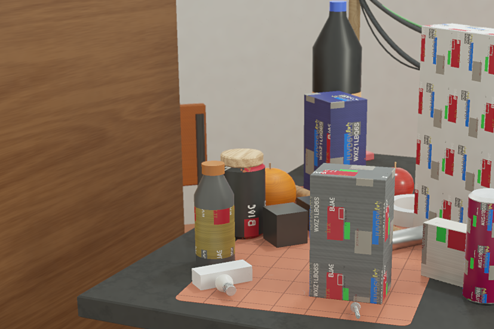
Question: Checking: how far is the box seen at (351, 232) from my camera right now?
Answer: Around 1116 millimeters.

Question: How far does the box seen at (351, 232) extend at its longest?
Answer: Around 165 millimeters.

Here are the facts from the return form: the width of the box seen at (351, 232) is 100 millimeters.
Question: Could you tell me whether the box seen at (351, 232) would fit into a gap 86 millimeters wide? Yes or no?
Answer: No.

